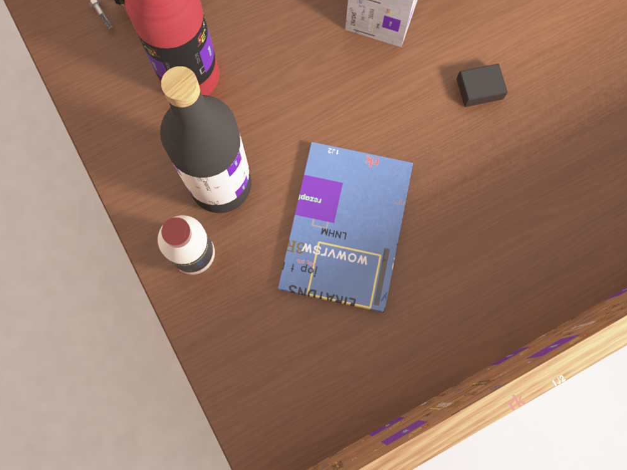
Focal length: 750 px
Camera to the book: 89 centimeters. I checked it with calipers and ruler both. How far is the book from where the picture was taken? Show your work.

Depth = 89.0 cm (from the question)
Answer: 89.0 cm
